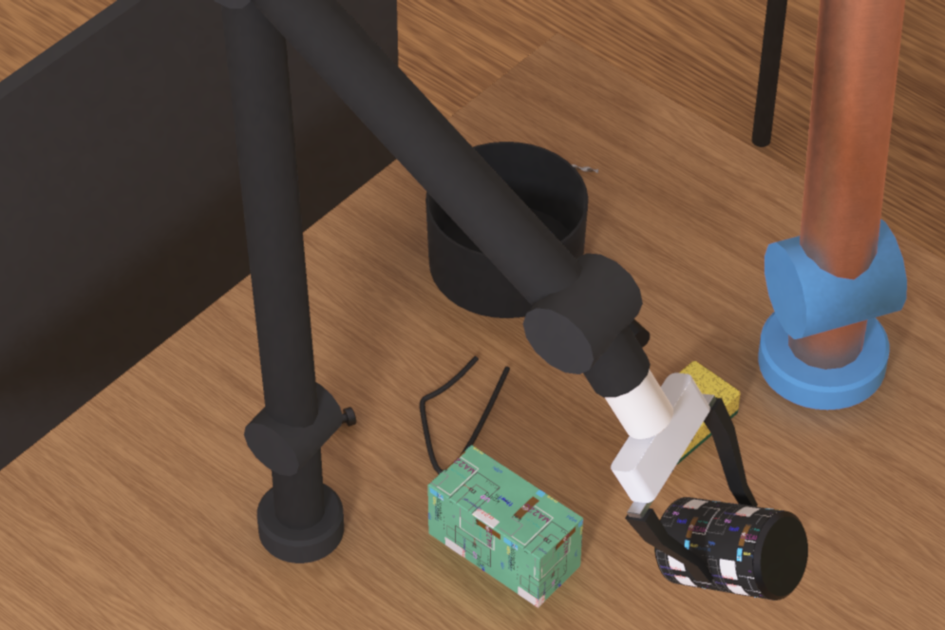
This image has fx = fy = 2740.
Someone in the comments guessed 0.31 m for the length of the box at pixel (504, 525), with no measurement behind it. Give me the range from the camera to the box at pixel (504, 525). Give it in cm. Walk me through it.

Real size ≈ 16.2 cm
Edges: (435, 479), (574, 572)
Size in the image = sqrt((574 - 435)^2 + (572 - 479)^2) = 167 px
Depth = focal length * real size / size in the image = 2740 * 16.2 / 167 = 265.8 cm
